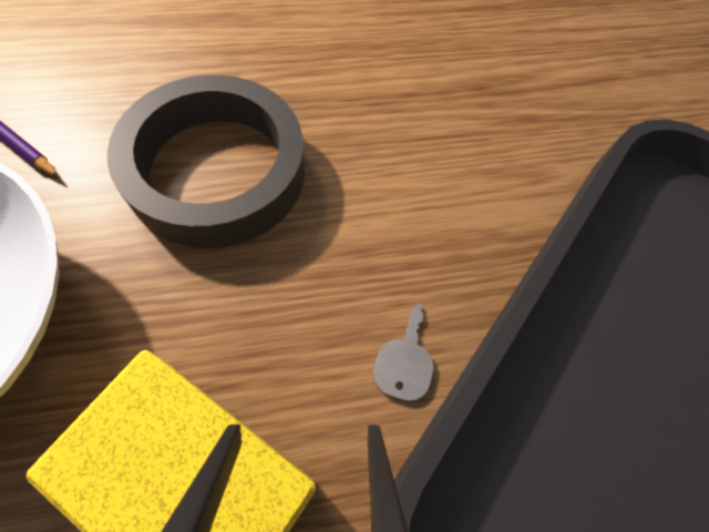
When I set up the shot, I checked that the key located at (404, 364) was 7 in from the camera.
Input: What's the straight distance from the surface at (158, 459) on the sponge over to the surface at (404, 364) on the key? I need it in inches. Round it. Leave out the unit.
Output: 4
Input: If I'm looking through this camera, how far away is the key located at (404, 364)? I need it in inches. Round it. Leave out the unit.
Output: 7
